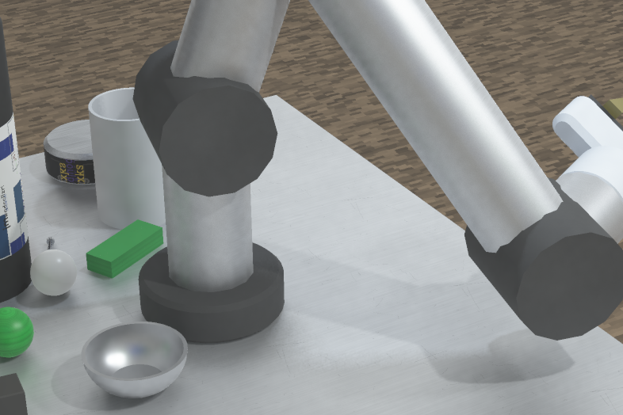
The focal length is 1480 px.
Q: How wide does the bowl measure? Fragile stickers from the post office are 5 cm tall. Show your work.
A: Depth ≈ 111.7 cm
Opposite edges: (82, 359), (185, 359)
Size in pixels = 185 - 82 = 103 px
True size = depth · size in pixels / focal length = 111.7 · 103 / 1480 = 7.8 cm
